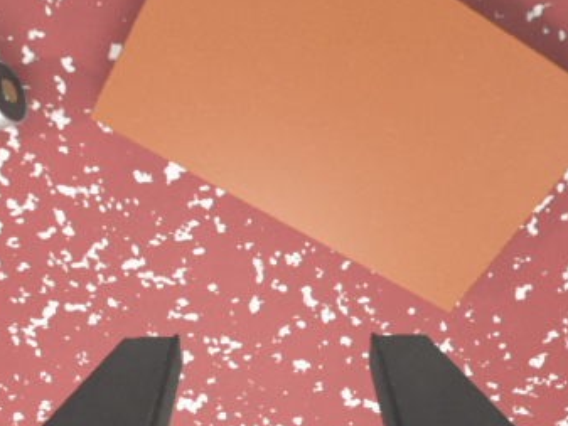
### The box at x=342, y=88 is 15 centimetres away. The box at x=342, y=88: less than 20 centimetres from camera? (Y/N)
Y

